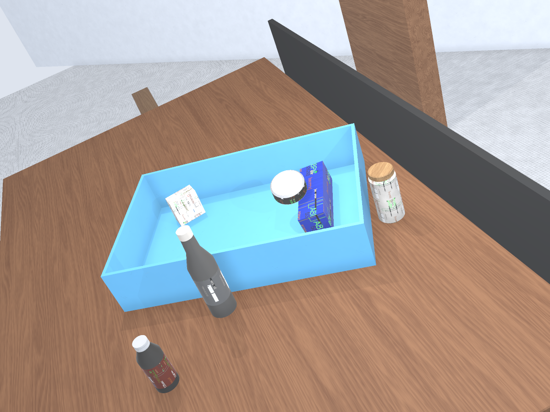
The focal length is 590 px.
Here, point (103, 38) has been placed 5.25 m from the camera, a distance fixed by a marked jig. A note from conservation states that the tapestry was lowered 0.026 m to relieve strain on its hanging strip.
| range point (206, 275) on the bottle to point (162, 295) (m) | 0.21 |
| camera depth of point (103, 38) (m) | 5.25 |
